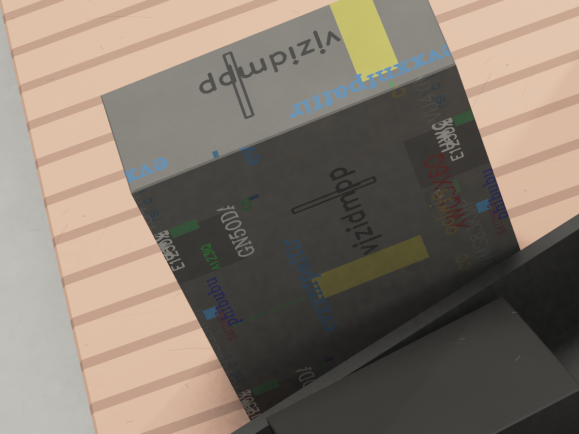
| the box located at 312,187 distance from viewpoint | 1.35 m. |
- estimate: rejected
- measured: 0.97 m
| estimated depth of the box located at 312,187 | 0.97 m. |
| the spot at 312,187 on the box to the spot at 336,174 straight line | 0.01 m. |
